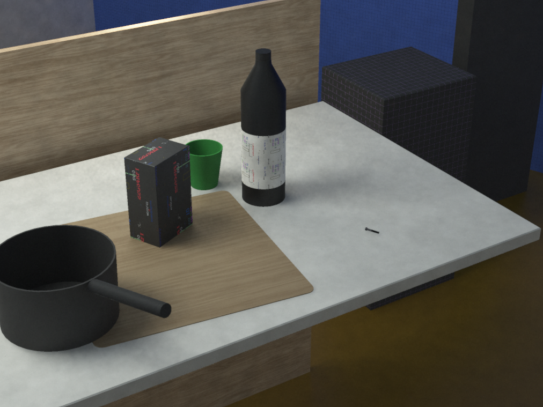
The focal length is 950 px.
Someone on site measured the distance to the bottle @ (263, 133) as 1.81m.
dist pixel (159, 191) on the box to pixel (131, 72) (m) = 0.48
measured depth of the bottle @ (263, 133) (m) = 1.81
